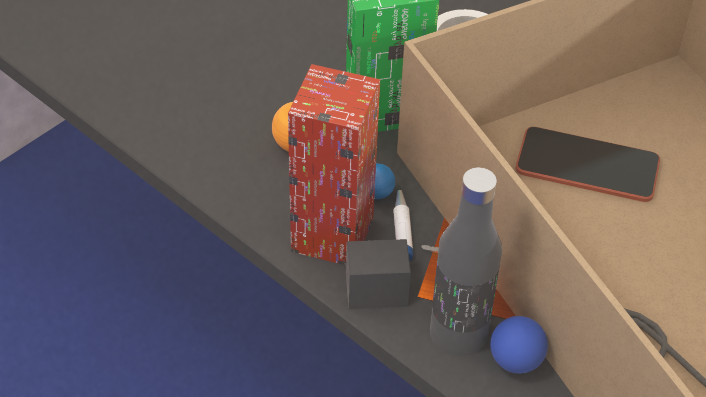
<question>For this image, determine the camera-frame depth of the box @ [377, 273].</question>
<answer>roughly 1.32 meters</answer>
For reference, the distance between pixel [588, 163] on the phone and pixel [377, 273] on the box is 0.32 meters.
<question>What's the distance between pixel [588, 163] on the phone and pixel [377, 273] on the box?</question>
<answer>0.32 meters</answer>
